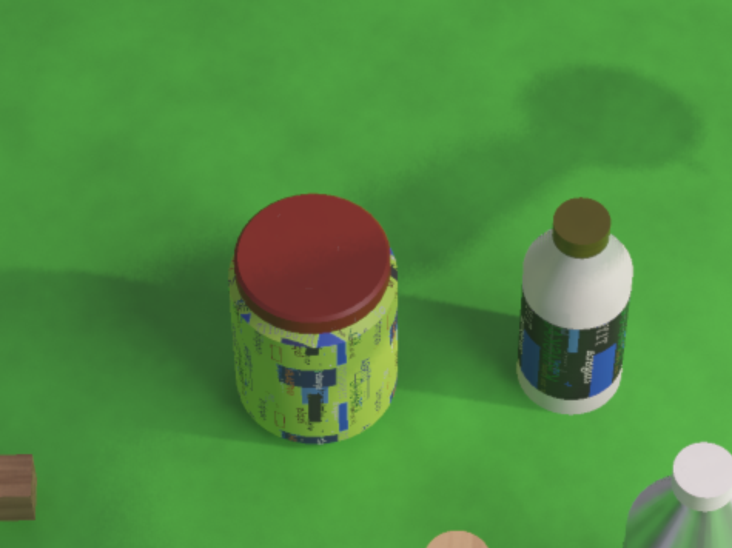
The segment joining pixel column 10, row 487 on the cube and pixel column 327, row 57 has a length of 0.35 meters.
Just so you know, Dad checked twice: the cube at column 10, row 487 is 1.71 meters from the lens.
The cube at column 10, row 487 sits 1.71 meters from the camera.
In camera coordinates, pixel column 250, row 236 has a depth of 1.68 meters.
